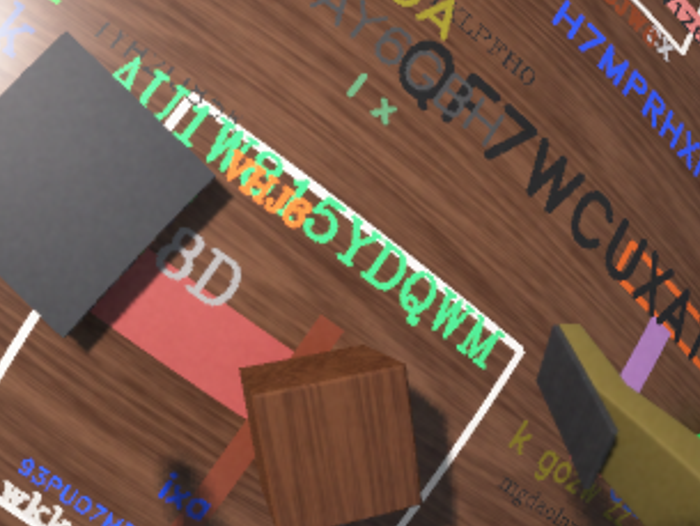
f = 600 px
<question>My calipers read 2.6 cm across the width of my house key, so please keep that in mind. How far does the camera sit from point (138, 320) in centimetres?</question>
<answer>17.2</answer>
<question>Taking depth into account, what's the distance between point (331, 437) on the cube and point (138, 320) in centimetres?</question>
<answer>6.9</answer>
